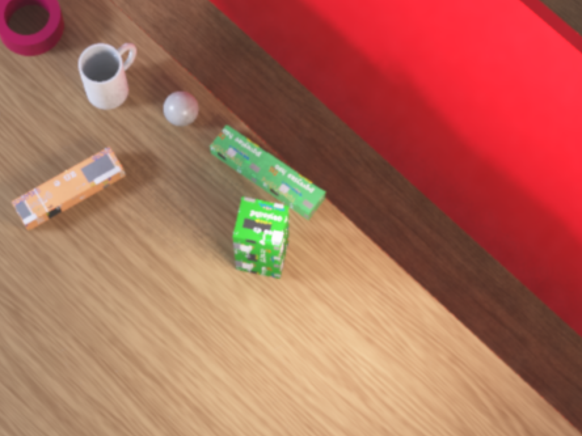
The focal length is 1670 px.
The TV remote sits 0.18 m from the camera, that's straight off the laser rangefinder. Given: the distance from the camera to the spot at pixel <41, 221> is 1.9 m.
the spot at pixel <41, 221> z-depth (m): 1.9
